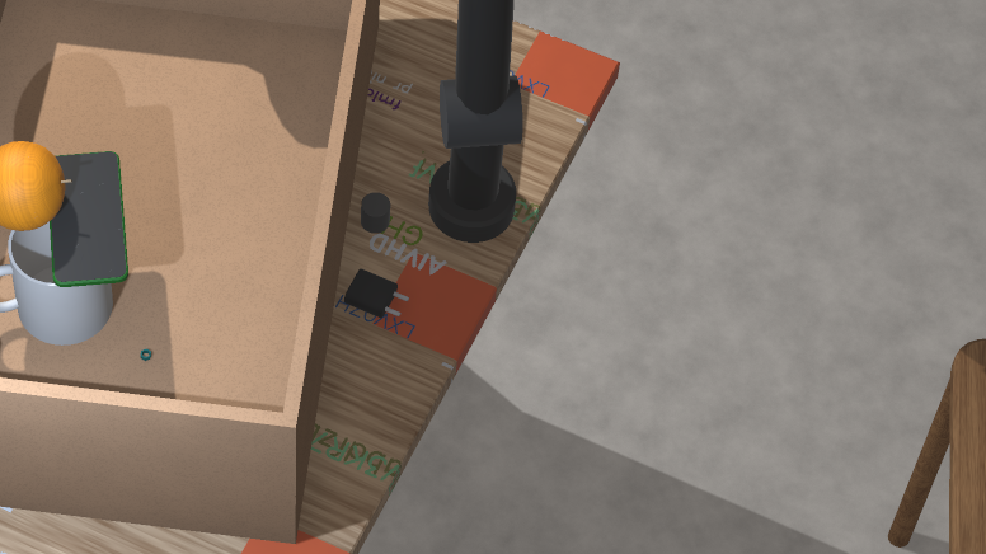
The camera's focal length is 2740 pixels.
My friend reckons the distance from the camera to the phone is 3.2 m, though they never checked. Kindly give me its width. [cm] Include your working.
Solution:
Depth ≈ 255.4 cm
Edges: (49, 222), (124, 216)
Size in pixels = √((124 − 49)² + (222 − 216)²) = 75 px
Physical size = depth × size in pixels ÷ focal length = 255.4 × 75 ÷ 2740 = 7.0 cm
